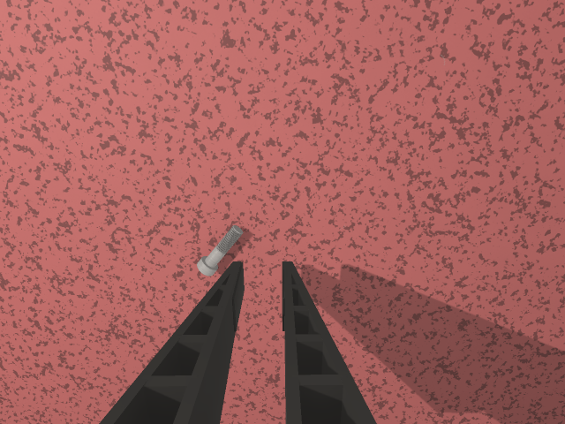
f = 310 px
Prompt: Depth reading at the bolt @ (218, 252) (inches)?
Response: 8 inches

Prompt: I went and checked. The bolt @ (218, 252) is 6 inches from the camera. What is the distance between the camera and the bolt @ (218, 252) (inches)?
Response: 6 inches

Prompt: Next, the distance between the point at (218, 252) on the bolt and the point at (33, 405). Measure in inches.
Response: 6 inches

